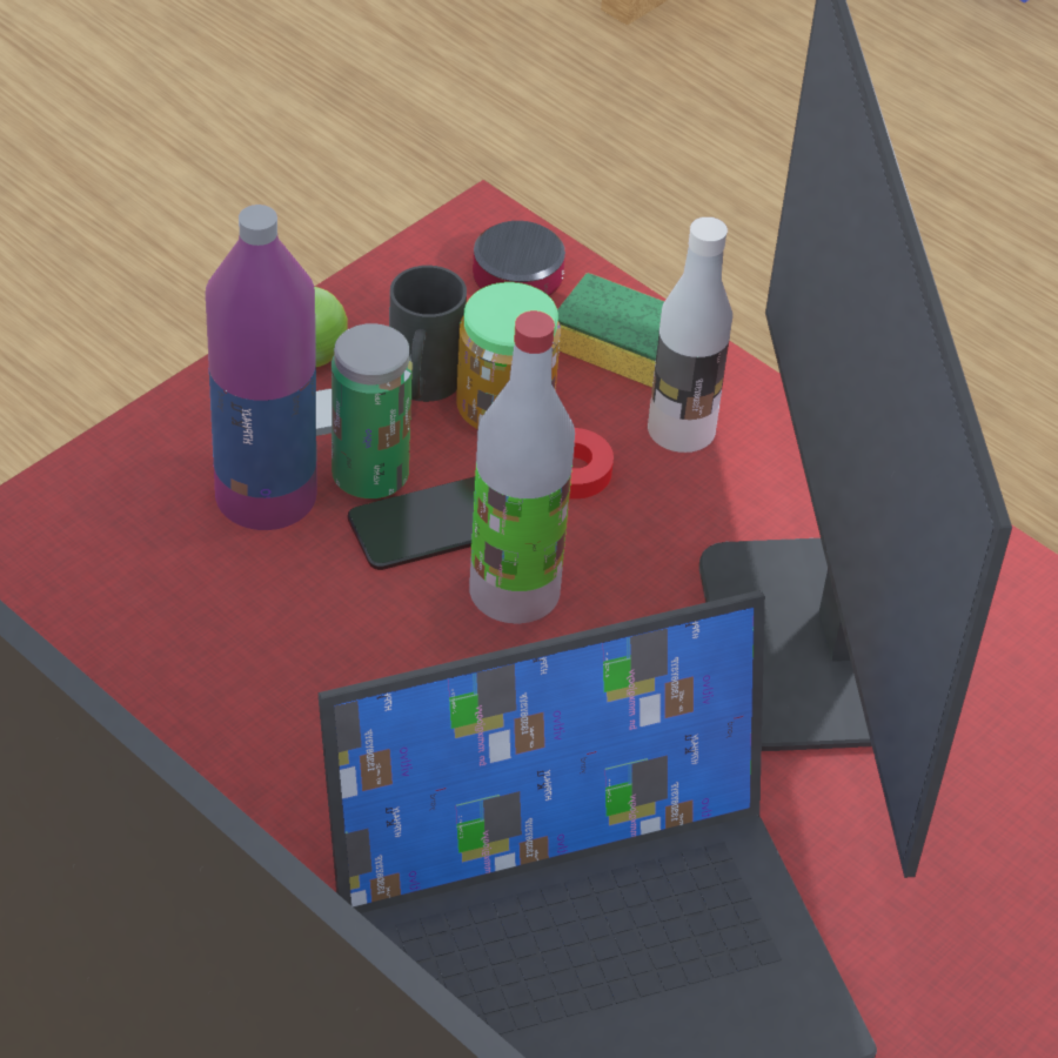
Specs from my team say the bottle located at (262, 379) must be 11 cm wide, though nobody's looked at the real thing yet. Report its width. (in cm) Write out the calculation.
Depth ≈ 212.0 cm
Endpoints: (208, 368), (315, 366)
Size in pixels = √((315 - 208)² + (368 - 366)²) = 107 px
Focal length ≈ 2620 px
Actual size = depth · size in pixels / focal length = 212.0 · 107 / 2620 = 8.7 cm
